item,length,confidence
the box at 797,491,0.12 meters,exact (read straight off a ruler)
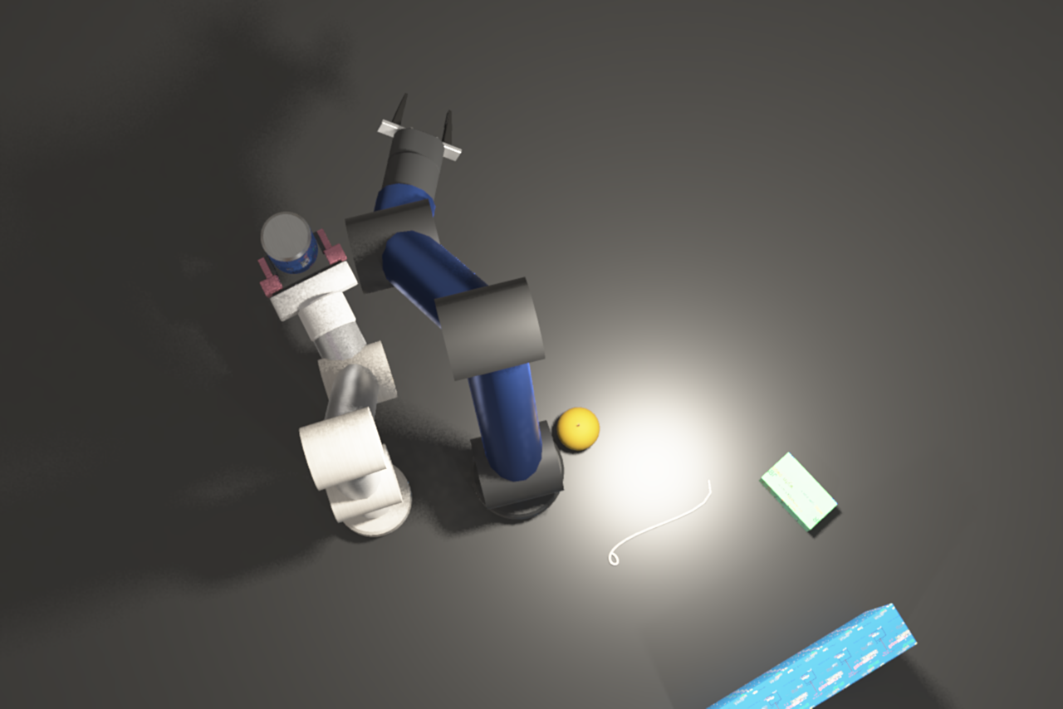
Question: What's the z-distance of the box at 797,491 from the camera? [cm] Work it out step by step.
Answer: True size = 12.0 cm (from the question)
Edges: (774, 466), (822, 517)
Apparent size = sqrt((822 - 774)**2 + (517 - 466)**2) = 70 px
Focal length ~ 1810 px
Depth = focal length * true size / apparent size = 1810 * 12.0 / 70 = 310.3 cm
